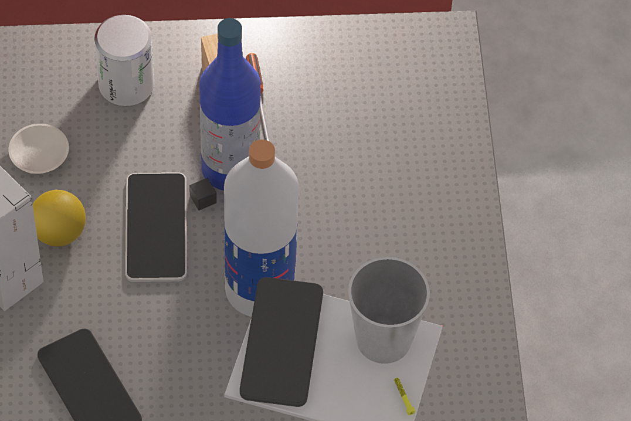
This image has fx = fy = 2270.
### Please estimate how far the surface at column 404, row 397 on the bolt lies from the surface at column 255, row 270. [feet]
1.3 feet

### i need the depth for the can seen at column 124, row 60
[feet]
9.5 feet

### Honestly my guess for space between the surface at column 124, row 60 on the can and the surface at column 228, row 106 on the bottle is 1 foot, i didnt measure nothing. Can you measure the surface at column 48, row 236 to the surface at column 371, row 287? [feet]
1.9 feet

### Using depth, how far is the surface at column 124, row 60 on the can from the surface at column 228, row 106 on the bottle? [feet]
0.7 feet

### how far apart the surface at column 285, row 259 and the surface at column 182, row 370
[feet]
0.6 feet

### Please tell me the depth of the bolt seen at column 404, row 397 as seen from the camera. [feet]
7.9 feet

